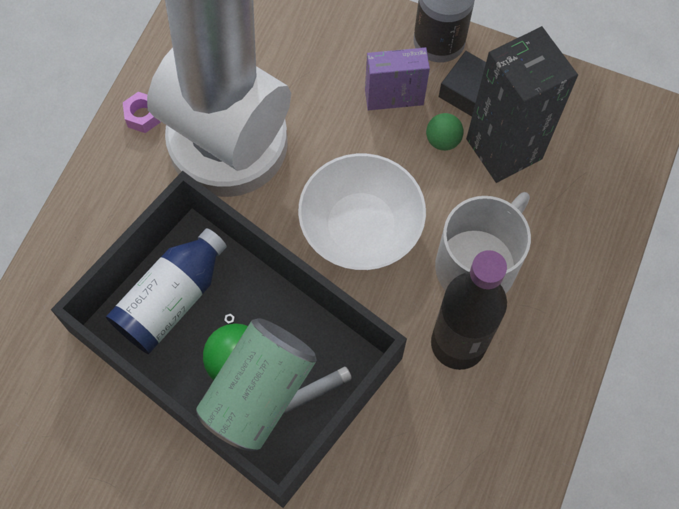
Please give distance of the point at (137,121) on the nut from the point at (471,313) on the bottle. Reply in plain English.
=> Measured in 3D, the distance from the point at (137,121) on the nut to the point at (471,313) on the bottle is 0.47 m.
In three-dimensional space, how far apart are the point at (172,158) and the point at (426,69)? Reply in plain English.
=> Going straight from the point at (172,158) to the point at (426,69) covers 0.3 m.
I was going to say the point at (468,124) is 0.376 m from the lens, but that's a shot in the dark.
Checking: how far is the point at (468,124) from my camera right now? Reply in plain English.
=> The camera sees the point at (468,124) at a depth of 1.185 m.
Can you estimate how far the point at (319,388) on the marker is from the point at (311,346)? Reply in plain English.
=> A straight line from the point at (319,388) on the marker to the point at (311,346) would be 0.053 m long.
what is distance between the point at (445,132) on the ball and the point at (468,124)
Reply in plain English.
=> Between the point at (445,132) on the ball and the point at (468,124), the distance is 0.061 m.
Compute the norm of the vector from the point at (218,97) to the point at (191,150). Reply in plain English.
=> Straight-line distance, the point at (218,97) to the point at (191,150): 0.139 m.
